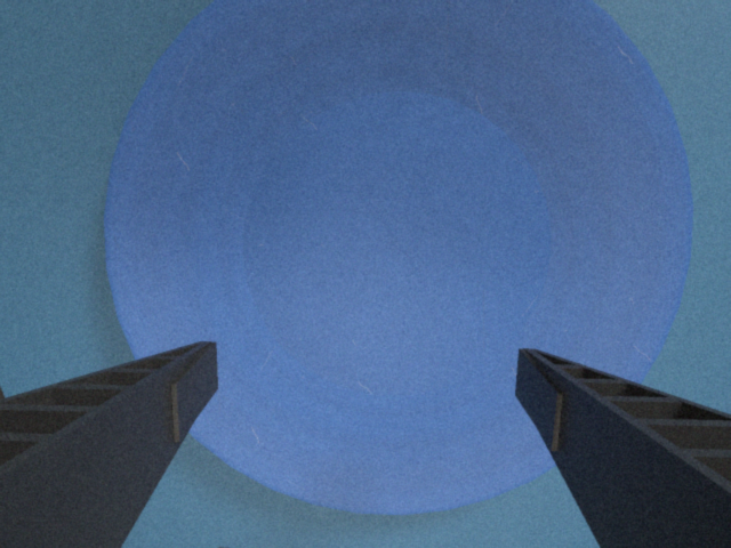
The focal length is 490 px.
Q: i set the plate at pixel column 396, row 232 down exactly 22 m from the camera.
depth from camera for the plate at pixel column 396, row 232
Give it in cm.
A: It looks closer to 22 cm, so I'd double-check that 22 m.
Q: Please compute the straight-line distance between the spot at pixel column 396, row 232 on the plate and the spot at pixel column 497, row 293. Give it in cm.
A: around 6 cm
